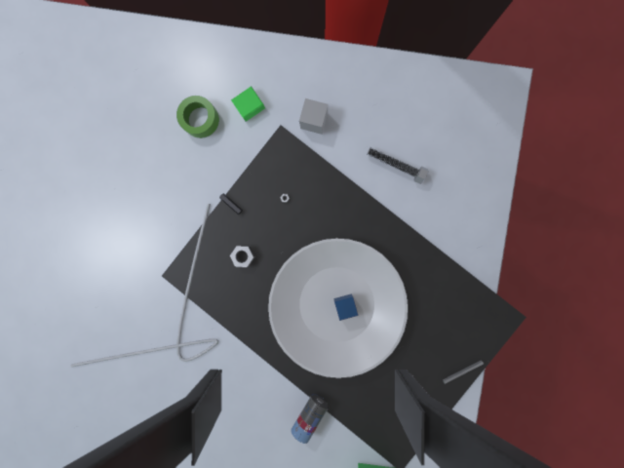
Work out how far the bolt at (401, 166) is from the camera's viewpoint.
The depth is 416 millimetres.
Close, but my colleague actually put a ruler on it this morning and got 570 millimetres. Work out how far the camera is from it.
Based on your figure, 570 millimetres.
